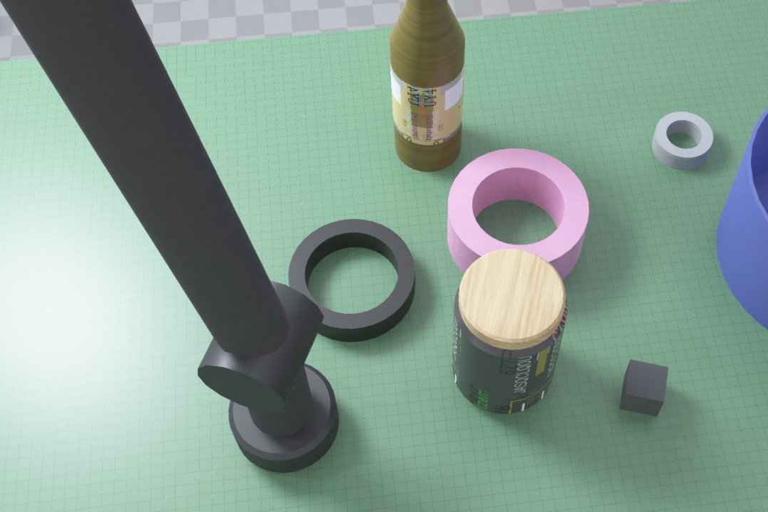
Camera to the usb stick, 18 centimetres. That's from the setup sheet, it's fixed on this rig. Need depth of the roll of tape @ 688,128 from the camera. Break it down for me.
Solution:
Real span: about 5.0 cm
Edges: (655, 131), (709, 149)
Span in the image = sqrt((709 - 655)^2 + (149 - 131)^2) = 57 px
Focal length: about 1060 px
Depth = focal length * real span / span in the image = 1060 * 5.0 / 57 = 93.0 cm
